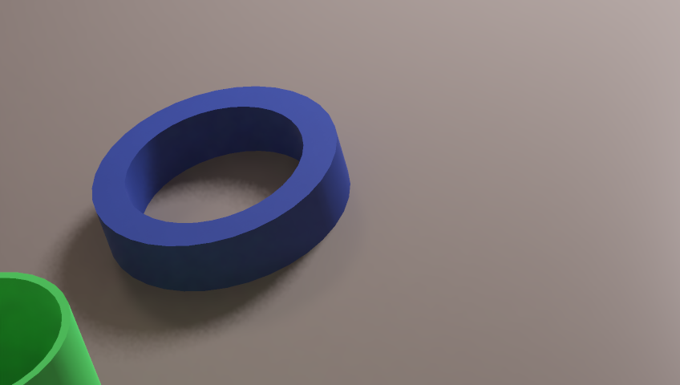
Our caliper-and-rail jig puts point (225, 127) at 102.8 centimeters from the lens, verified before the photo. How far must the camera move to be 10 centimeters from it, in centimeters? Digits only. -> 92.8
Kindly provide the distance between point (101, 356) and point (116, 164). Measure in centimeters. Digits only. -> 9.5
